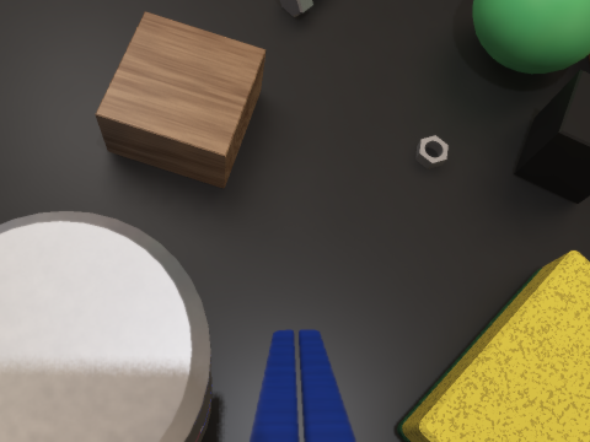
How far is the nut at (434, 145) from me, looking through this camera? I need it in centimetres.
I'd estimate 29.4 cm.
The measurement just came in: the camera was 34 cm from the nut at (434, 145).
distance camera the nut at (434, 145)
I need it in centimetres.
34 cm from the camera.
